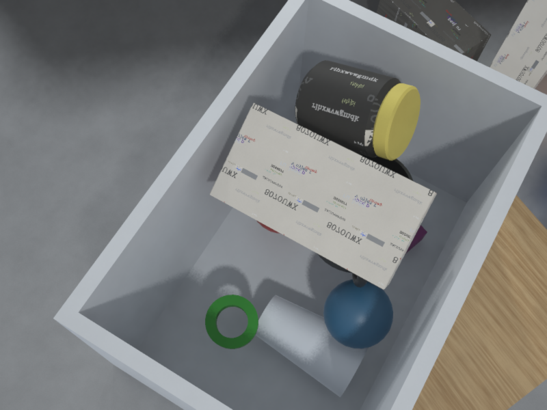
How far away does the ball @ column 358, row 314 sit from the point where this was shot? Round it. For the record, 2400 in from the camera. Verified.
That 2400 in doesn't fit this picture. I'd estimate 23 in.

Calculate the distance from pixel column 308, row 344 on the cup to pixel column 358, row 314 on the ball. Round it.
about 3 in

